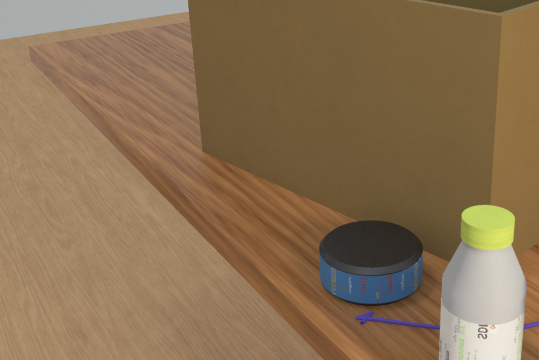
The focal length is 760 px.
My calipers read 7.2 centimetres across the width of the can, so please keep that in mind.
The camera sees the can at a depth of 51.9 centimetres.
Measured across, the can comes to 7.2 centimetres.
